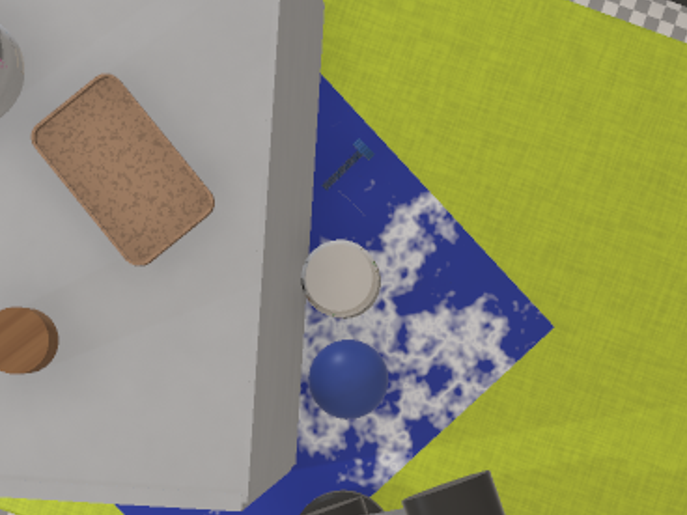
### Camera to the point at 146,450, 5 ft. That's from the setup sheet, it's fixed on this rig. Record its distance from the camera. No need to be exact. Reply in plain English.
It's 5 ft.

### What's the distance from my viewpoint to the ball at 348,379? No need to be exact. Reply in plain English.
7 ft.

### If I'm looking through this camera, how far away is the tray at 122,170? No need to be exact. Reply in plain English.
The depth is 5 ft.

